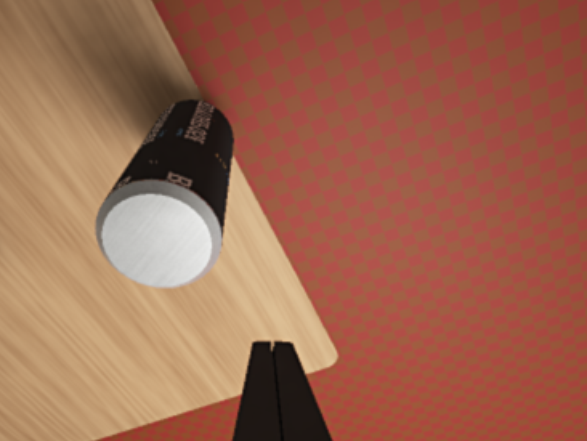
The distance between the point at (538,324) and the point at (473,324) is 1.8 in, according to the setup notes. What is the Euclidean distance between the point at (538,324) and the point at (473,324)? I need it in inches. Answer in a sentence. The 3D distance between the point at (538,324) and the point at (473,324) comes to 1.8 in.
